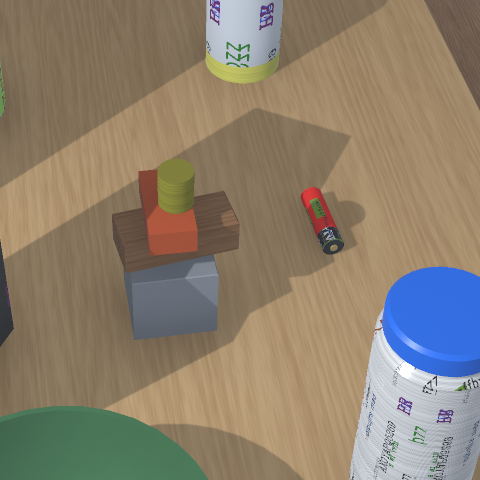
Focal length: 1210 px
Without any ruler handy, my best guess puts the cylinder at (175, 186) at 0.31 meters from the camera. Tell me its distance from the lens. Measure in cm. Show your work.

Real span ≈ 3.0 cm
Endpoints: (175, 159), (175, 213)
Span in pixels = 213 - 159 = 54 px
Depth = focal length * real span / span in pixels = 1210 * 3.0 / 54 = 67.2 cm
